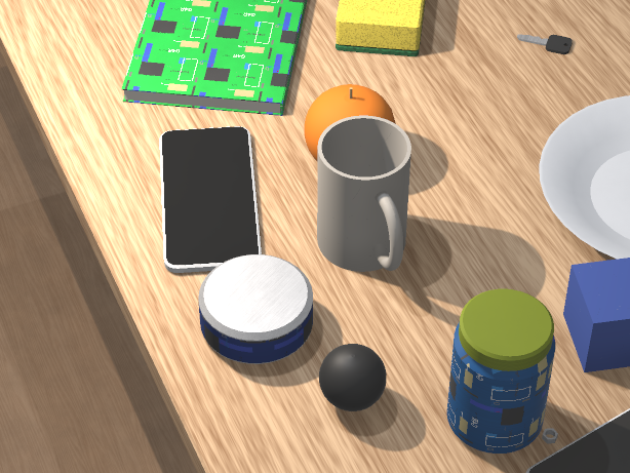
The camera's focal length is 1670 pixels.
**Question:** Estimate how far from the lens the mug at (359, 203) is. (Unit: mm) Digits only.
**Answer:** 1240

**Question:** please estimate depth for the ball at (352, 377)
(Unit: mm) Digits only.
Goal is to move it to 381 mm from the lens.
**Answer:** 1168

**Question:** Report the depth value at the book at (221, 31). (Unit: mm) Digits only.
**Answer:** 1471

